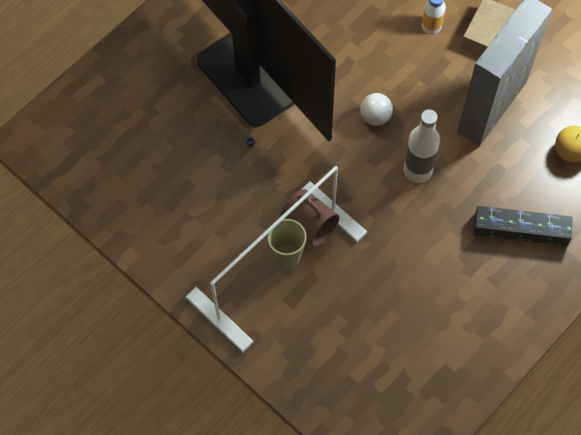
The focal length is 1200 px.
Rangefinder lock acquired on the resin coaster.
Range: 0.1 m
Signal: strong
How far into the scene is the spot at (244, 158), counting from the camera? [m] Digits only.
2.47
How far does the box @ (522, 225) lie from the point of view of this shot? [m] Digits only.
2.36
